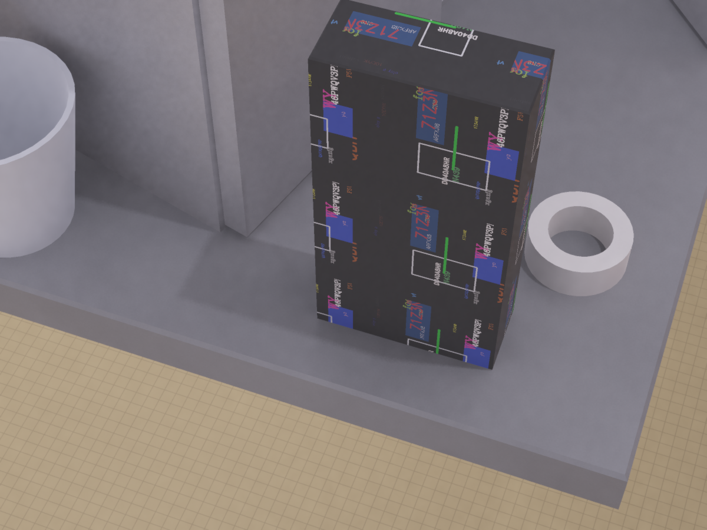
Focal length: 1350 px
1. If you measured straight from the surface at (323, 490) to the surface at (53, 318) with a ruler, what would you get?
939 mm
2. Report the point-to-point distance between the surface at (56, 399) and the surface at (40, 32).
1054 mm
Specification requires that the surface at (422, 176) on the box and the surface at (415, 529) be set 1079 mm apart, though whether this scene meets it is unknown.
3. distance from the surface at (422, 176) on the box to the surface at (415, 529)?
1056 mm
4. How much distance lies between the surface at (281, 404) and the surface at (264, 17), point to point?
1093 mm
